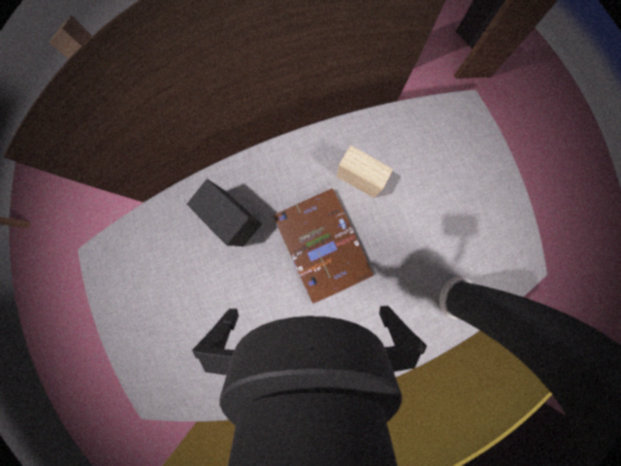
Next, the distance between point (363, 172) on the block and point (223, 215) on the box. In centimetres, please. 24.5 centimeters.
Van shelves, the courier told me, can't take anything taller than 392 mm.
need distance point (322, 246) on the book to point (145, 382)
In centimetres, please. 62 centimeters.
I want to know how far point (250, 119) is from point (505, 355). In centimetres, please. 113.9 centimeters.
